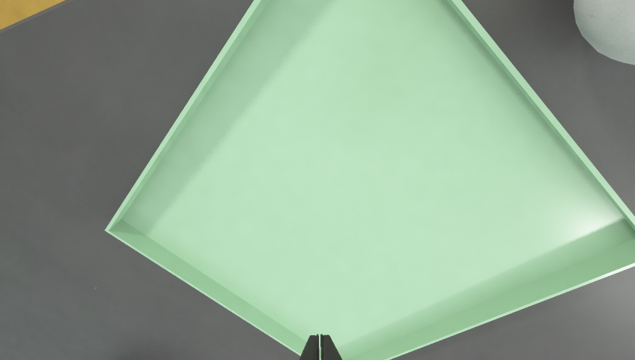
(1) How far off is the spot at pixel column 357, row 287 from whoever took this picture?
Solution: 24.4 centimetres
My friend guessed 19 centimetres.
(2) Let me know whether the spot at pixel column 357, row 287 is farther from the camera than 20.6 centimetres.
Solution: Yes
